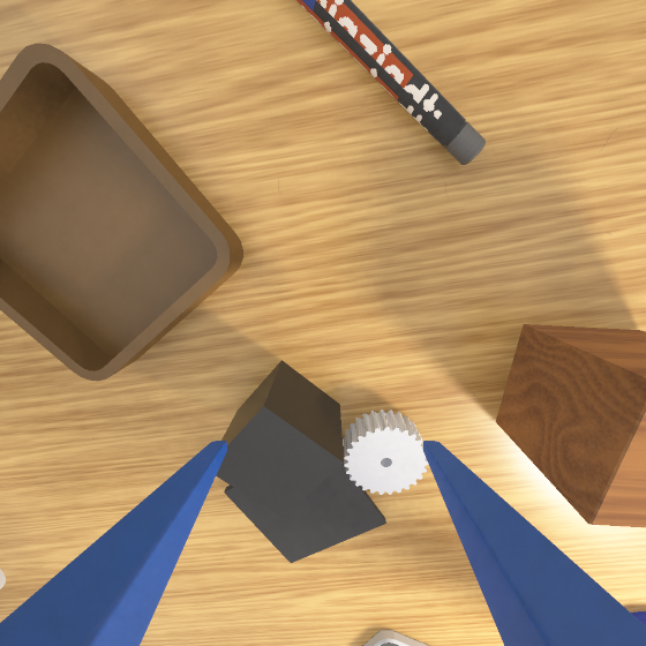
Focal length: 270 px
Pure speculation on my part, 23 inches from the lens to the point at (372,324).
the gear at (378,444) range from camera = 6 inches.
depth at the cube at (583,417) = 4 inches.
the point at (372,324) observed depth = 6 inches.
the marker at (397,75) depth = 4 inches.
